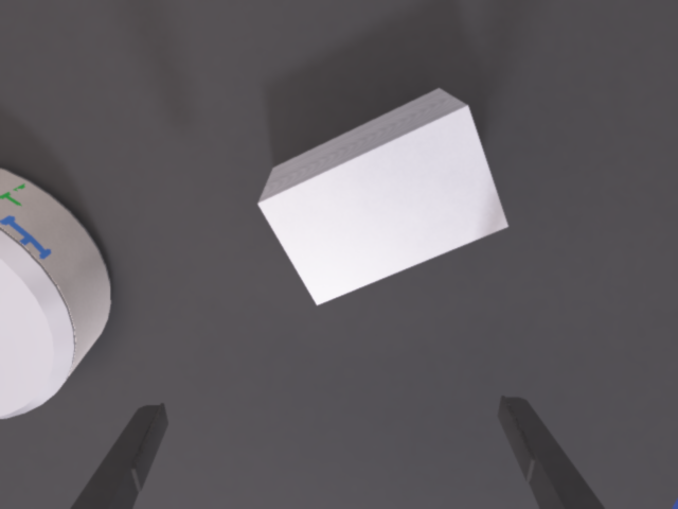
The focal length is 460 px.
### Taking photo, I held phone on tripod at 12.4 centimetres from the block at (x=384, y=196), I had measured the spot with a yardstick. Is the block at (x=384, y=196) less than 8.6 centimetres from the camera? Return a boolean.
False

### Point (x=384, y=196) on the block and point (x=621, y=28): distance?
9 centimetres.

